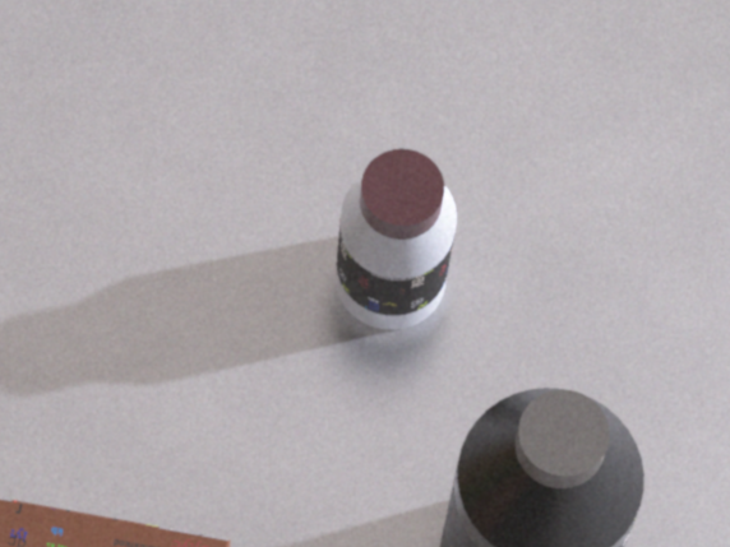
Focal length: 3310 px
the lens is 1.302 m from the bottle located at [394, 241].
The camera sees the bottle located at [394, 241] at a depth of 1.302 m.
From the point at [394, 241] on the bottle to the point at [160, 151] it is 0.144 m.
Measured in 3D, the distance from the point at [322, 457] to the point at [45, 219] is 0.155 m.
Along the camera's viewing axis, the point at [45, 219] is 1.386 m out.
